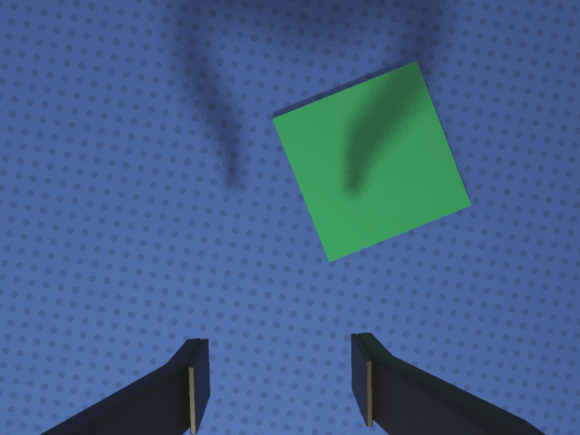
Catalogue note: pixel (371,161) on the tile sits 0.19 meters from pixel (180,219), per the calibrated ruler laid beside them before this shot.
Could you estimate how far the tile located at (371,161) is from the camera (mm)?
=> 356 millimeters
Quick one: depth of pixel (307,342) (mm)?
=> 372 millimeters
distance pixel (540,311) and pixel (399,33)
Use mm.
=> 304 millimeters
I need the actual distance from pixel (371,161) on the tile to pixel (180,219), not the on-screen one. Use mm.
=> 190 millimeters
